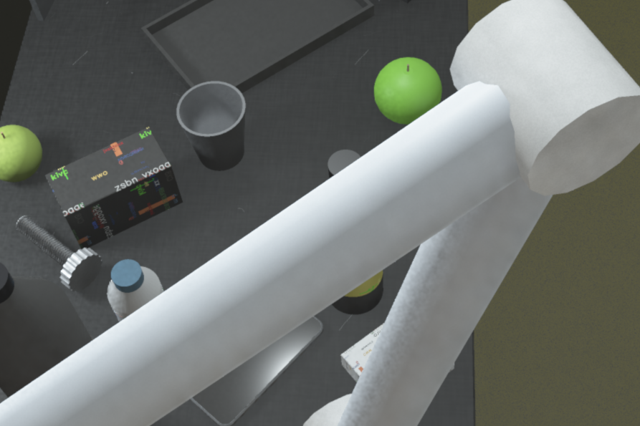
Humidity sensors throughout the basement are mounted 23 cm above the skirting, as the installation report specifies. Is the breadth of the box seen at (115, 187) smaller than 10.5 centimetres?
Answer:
No
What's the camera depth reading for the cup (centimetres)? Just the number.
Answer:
119.3
